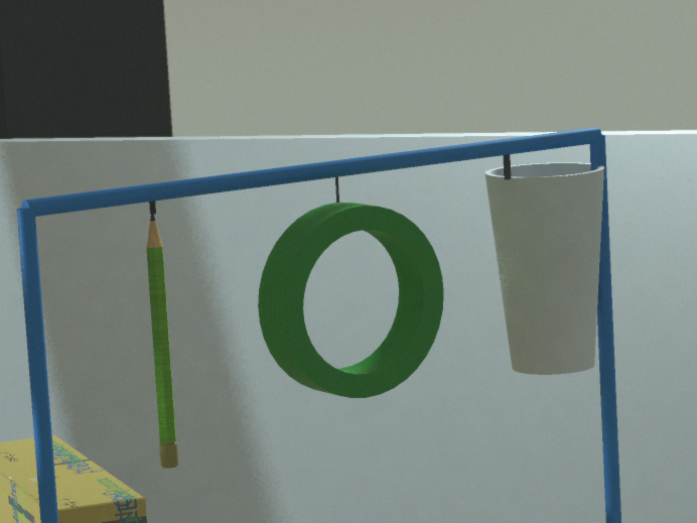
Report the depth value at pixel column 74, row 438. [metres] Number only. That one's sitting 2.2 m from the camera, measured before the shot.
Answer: 2.2
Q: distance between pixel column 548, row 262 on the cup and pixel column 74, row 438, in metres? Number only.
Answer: 0.8
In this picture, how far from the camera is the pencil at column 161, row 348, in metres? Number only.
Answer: 1.4
